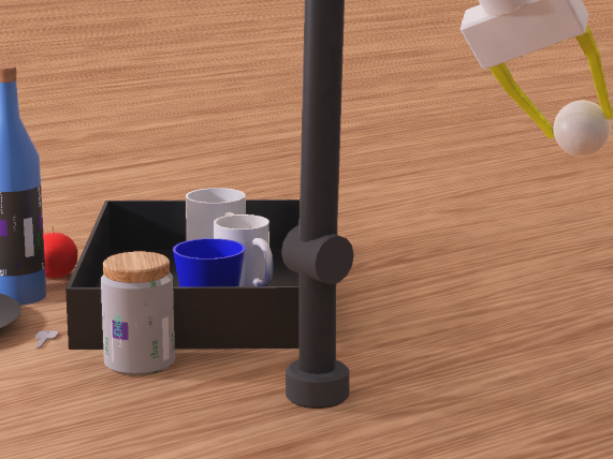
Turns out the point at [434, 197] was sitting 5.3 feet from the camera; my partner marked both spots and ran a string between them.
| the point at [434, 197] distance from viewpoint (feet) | 5.3 |
